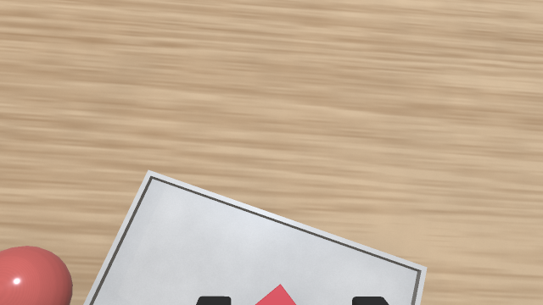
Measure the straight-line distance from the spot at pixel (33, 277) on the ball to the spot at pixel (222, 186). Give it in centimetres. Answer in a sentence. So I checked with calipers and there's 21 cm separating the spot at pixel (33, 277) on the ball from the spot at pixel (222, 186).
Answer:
The spot at pixel (33, 277) on the ball and the spot at pixel (222, 186) are 21 cm apart.
